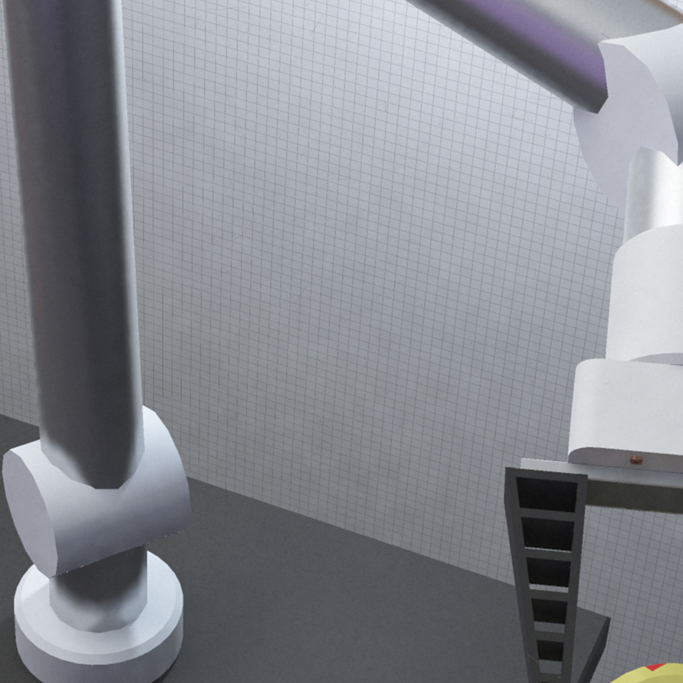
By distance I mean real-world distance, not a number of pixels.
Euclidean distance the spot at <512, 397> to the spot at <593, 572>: 172 mm
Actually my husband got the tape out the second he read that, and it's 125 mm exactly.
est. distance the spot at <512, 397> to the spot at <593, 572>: 125 mm
